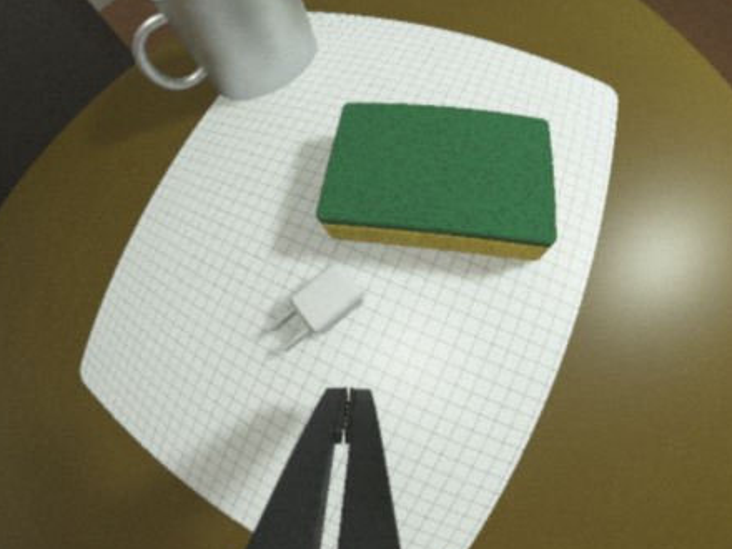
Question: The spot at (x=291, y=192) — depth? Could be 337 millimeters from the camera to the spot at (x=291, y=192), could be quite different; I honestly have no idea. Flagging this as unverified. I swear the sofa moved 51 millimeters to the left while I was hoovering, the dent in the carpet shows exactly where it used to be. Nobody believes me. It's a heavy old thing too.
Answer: approximately 204 millimeters

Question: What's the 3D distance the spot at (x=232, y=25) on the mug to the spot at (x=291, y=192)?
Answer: approximately 116 millimeters

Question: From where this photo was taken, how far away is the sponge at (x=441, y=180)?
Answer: approximately 158 millimeters

